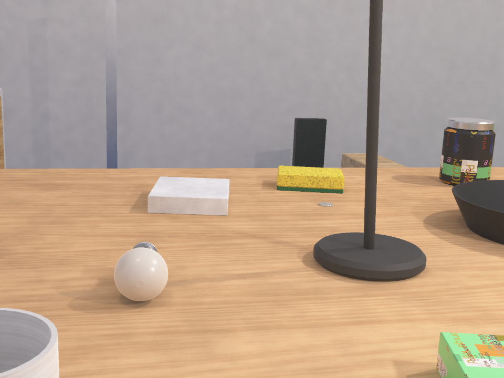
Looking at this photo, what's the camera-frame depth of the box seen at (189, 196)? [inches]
33.1 in.

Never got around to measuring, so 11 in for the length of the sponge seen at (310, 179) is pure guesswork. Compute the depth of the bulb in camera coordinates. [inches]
20.9 in.

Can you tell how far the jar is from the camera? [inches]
42.1 in.

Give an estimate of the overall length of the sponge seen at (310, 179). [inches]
4.1 in.

